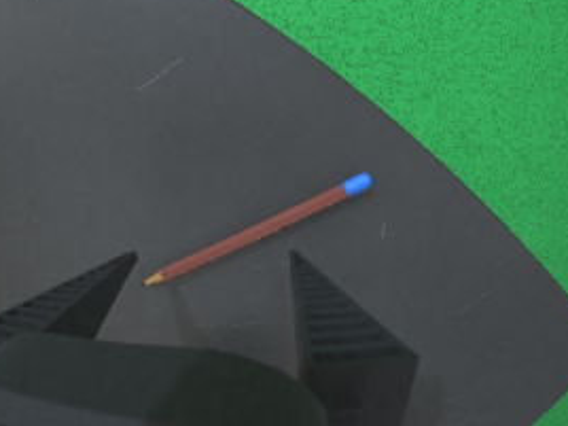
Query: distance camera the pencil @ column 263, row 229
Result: Around 0.181 meters.
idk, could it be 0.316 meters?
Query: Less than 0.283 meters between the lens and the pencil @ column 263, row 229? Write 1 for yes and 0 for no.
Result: 1
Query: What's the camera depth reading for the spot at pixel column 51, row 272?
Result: That's 0.193 meters.
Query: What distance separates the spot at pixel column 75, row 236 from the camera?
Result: It's roughly 0.185 meters from the lens.
